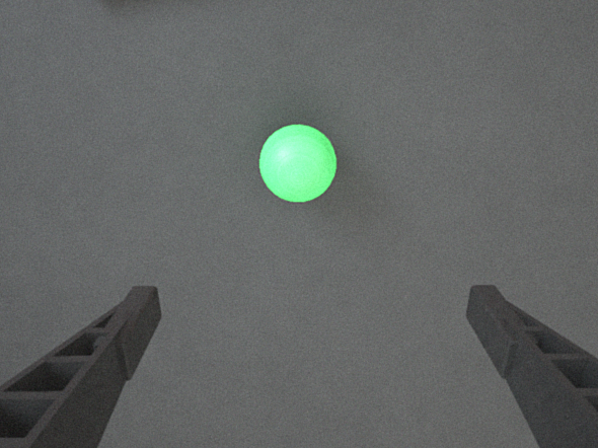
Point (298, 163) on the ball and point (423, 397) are 245 mm apart.
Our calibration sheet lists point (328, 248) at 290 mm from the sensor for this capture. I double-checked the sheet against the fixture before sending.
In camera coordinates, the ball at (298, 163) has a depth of 220 mm.
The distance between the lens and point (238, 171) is 265 mm.
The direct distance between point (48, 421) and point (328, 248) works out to 222 mm.
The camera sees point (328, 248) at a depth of 290 mm.
